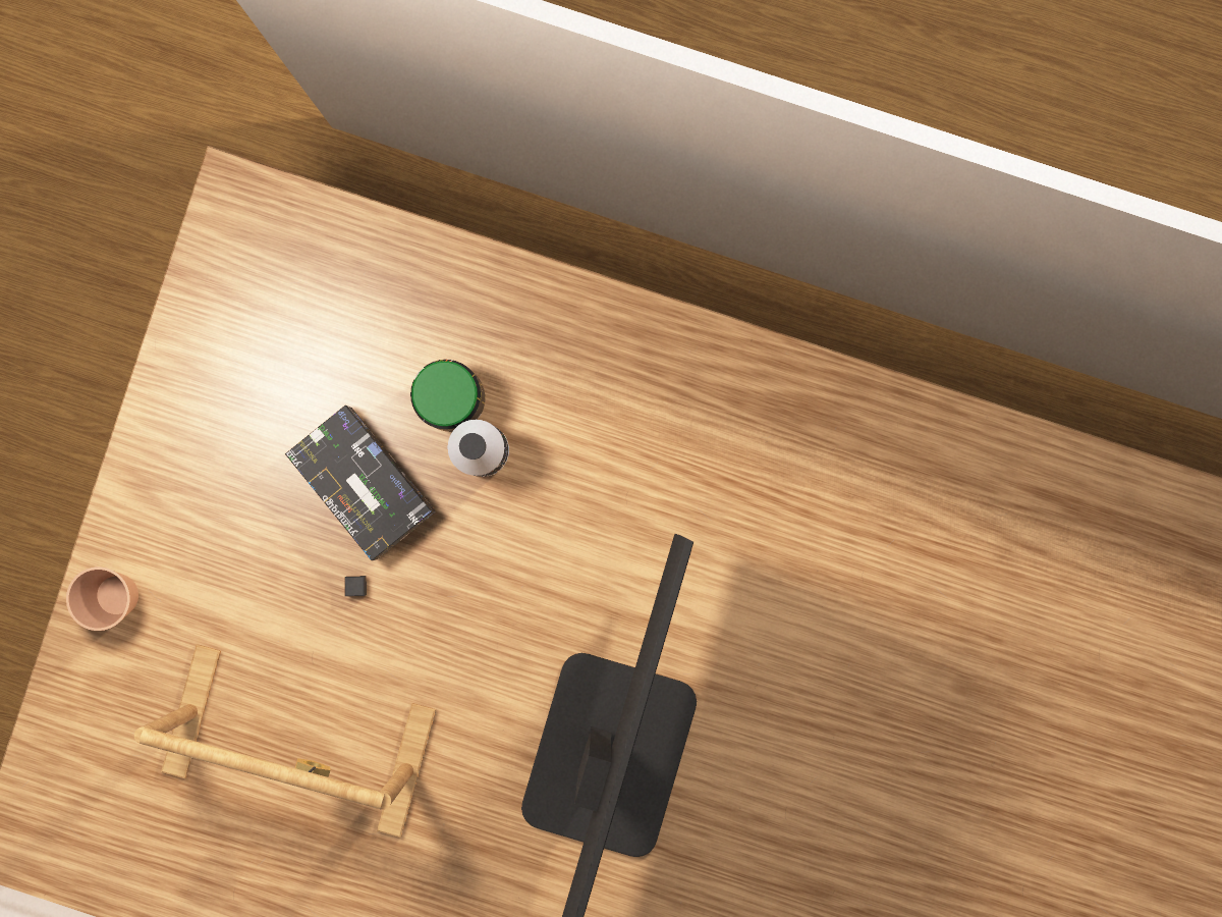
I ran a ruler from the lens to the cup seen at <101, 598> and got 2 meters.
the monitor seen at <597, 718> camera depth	2 meters.
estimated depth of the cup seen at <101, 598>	2 meters.
